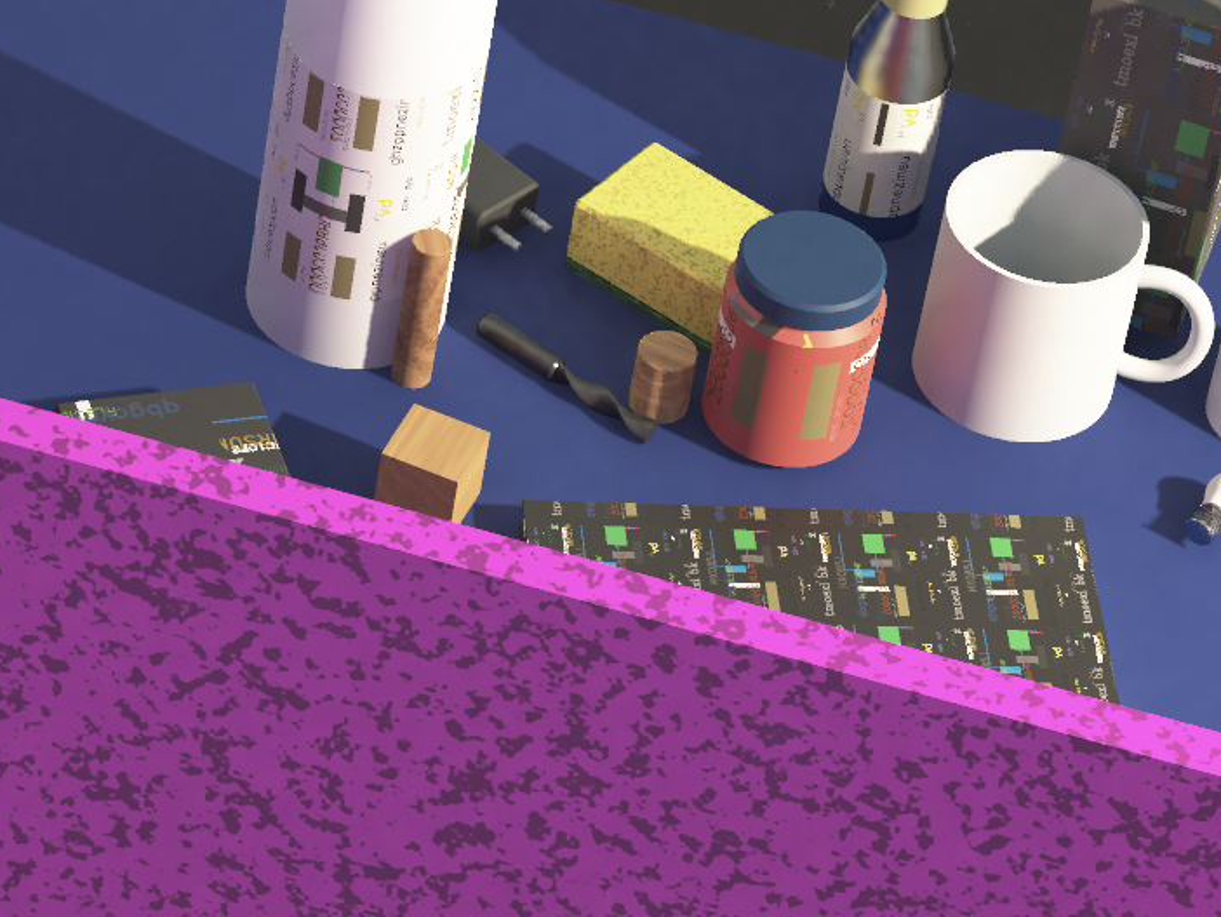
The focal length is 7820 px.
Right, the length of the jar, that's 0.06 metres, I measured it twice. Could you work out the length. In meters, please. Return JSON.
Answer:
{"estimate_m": 0.06}
